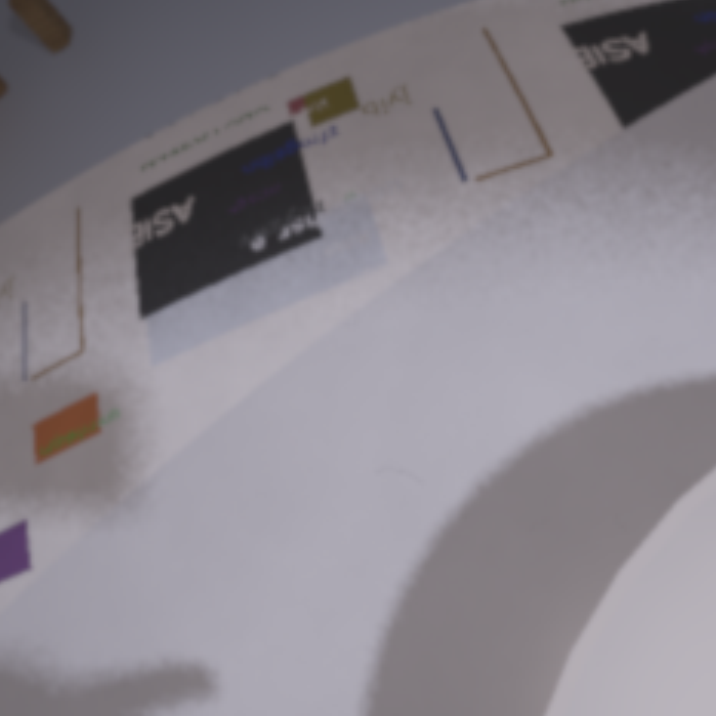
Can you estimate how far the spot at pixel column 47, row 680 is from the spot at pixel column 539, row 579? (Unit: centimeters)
15.9 cm.
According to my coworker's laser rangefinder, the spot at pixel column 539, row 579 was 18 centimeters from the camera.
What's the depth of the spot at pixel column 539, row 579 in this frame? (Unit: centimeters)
18 cm.
